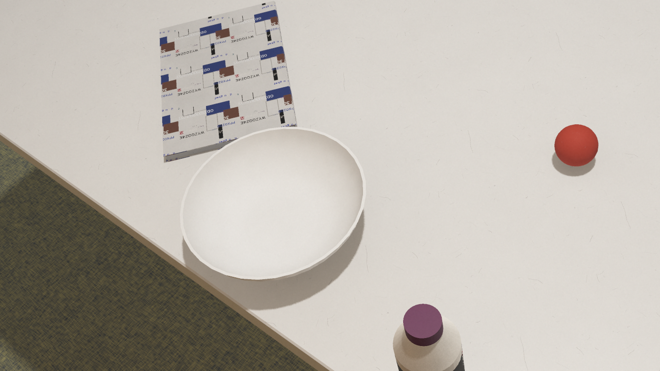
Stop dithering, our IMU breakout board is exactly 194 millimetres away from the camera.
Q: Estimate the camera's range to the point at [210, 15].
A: 1110 millimetres
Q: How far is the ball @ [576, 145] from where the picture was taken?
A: 815 millimetres
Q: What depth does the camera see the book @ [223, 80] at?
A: 1008 millimetres
